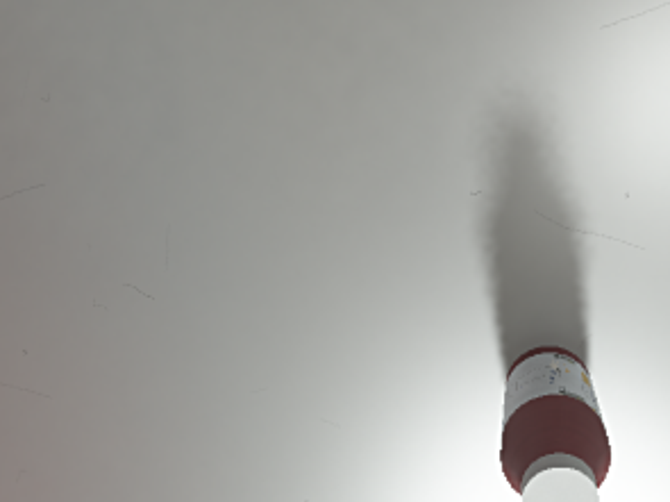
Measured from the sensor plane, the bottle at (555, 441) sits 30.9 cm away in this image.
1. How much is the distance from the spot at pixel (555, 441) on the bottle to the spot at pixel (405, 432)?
17.7 cm.
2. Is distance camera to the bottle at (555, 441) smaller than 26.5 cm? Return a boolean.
False
